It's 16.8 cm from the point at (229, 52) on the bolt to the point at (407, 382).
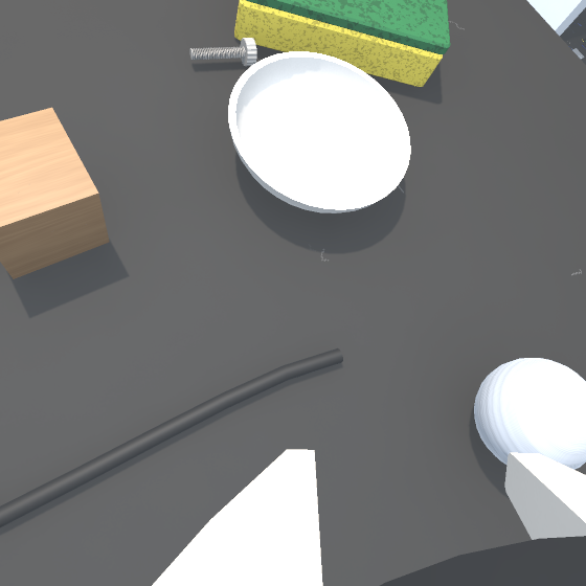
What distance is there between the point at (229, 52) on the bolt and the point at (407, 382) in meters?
0.168 m.
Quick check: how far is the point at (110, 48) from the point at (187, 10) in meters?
0.046 m.
